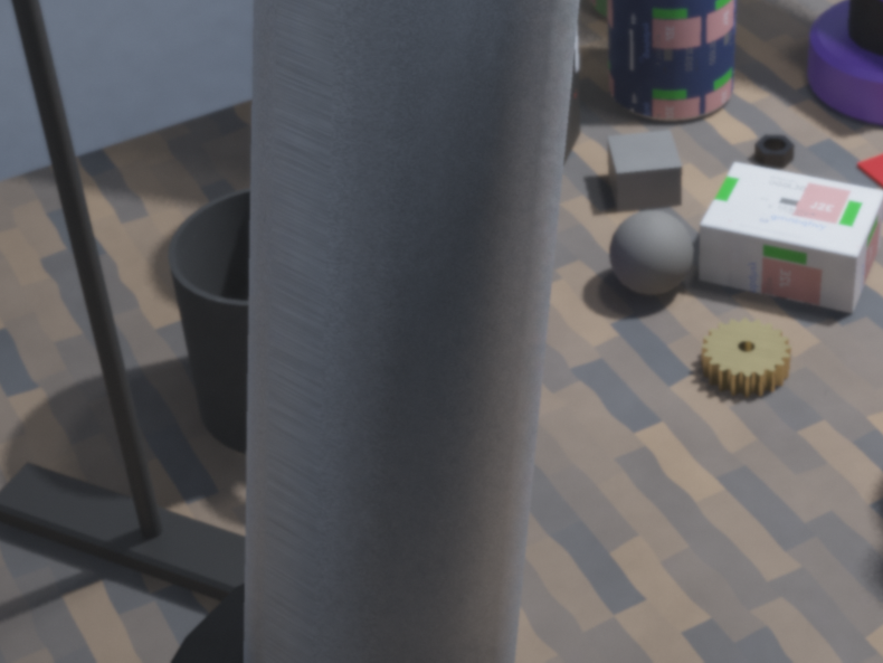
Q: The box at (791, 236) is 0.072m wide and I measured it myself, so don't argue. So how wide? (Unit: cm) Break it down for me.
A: Physical span = 7.2 cm, as given
Answer: 7.2 cm
